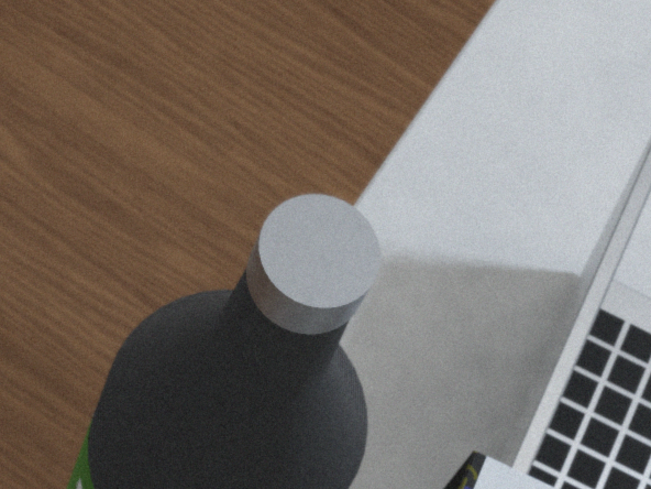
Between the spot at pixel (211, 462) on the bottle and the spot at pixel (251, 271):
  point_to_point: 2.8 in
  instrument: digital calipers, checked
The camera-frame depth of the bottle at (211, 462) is 23.4 in.
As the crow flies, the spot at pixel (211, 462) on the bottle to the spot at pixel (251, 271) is 2.8 in.
